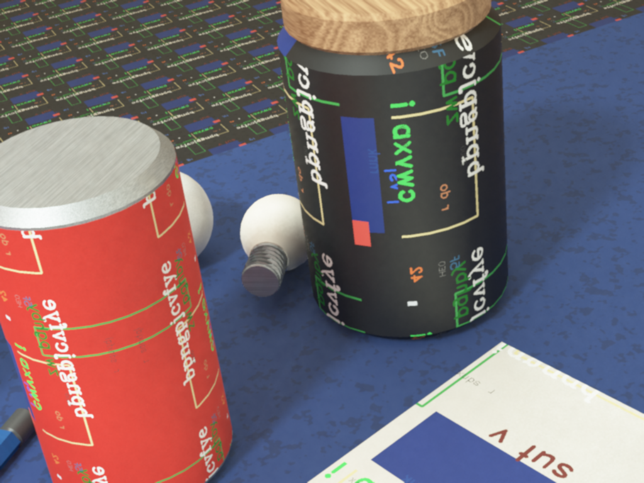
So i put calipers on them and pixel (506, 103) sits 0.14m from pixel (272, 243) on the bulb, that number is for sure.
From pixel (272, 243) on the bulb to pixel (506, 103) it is 0.14m.
